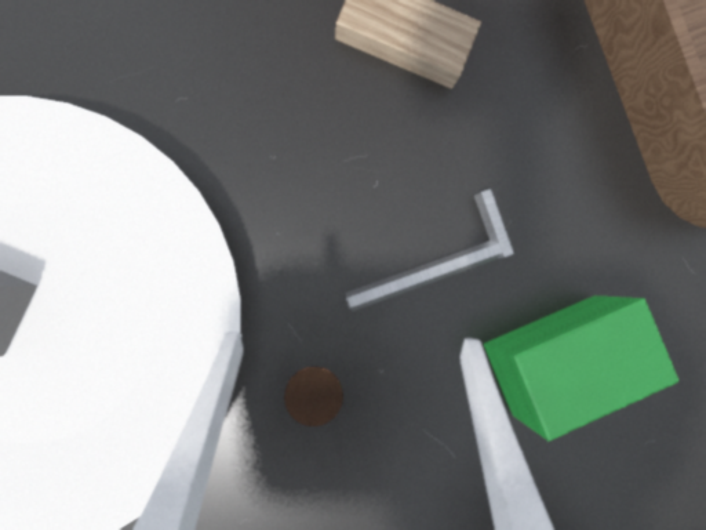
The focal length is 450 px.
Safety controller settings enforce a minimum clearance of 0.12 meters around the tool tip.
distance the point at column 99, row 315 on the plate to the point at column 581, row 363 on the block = 0.18 meters
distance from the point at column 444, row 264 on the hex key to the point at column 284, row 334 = 0.07 meters
